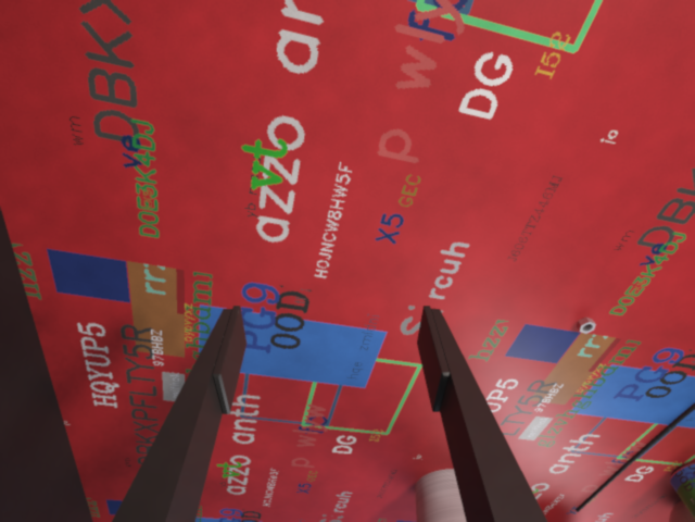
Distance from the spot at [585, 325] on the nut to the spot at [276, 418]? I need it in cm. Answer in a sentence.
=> As the crow flies, the spot at [585, 325] on the nut to the spot at [276, 418] is 24.5cm.
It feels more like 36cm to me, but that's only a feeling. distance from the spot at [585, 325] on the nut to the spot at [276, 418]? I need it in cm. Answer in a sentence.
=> The distance from the spot at [585, 325] on the nut to the spot at [276, 418] is 24.5cm.
